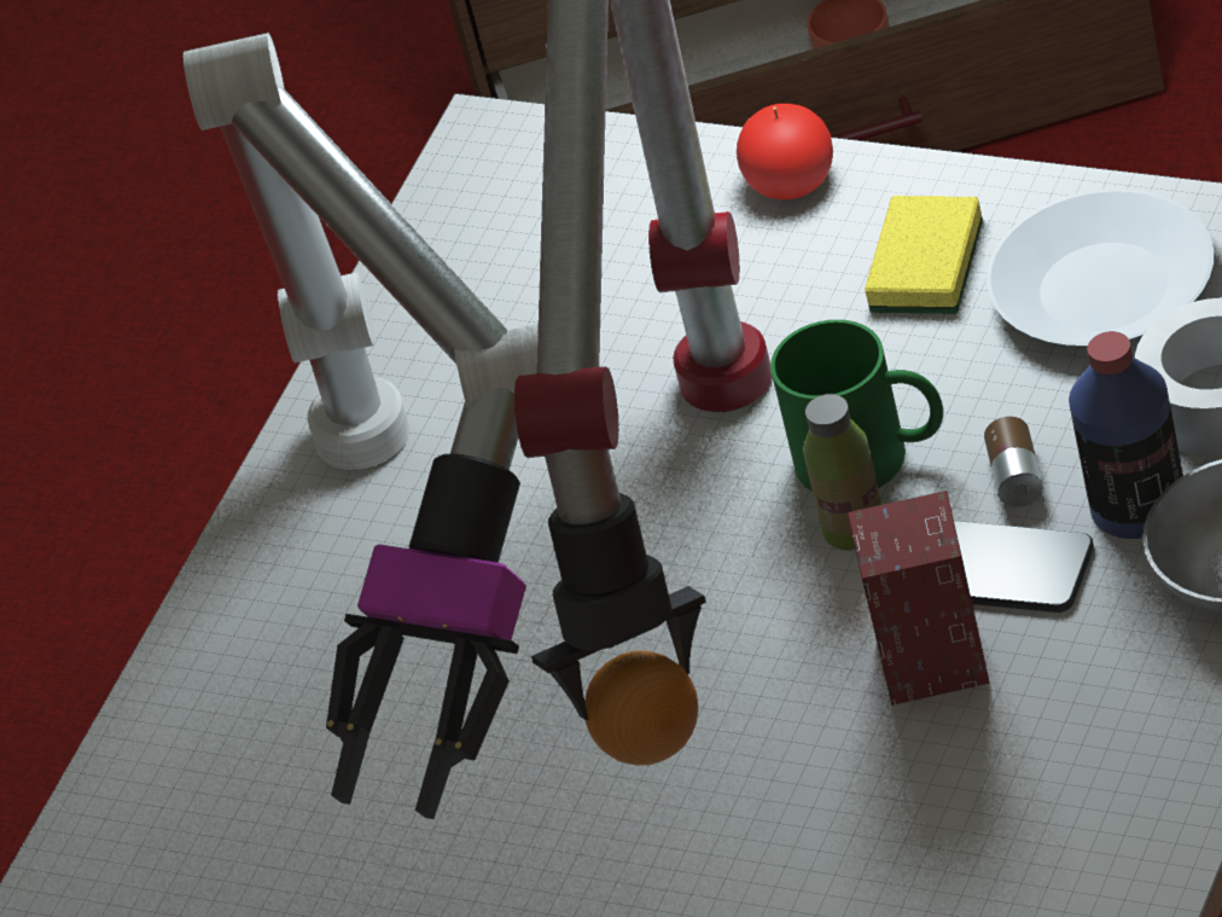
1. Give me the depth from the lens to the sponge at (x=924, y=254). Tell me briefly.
The sponge at (x=924, y=254) is at a depth of 4.61 m.
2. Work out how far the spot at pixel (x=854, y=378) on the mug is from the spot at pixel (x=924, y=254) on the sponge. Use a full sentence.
A string stretched from the spot at pixel (x=854, y=378) on the mug to the spot at pixel (x=924, y=254) on the sponge would measure 0.15 m.
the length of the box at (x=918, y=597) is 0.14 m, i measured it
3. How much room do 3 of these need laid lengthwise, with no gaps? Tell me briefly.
It works out to 0.42 m.
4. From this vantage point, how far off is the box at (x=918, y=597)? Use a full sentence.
The z-distance from the camera to the box at (x=918, y=597) is 4.21 m.
